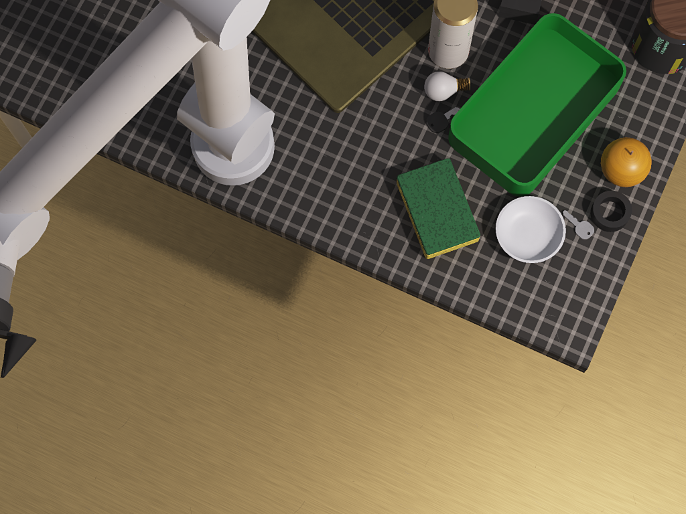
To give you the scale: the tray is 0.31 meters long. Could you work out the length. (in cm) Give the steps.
Real span: about 31.0 cm (from the question)
So the length is 31.0 cm.
